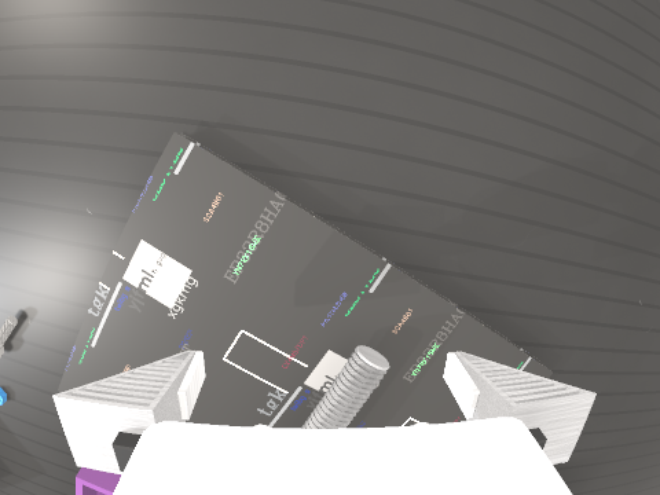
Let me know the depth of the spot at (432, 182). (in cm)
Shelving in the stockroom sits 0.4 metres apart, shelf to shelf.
16.5 centimeters
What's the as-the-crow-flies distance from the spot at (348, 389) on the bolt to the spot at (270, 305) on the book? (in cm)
4.6 centimeters
